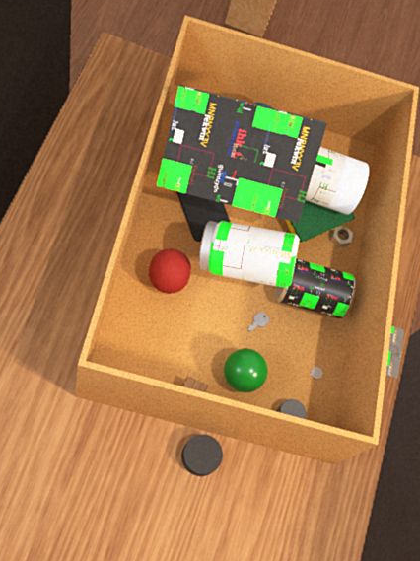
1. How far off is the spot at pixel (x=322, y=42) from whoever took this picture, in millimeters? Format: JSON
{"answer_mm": 2523}
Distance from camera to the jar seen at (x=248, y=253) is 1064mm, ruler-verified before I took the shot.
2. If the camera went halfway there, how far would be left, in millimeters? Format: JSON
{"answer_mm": 532}
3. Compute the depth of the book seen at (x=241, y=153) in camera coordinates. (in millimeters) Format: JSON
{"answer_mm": 1084}
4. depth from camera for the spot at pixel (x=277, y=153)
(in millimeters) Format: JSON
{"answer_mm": 1079}
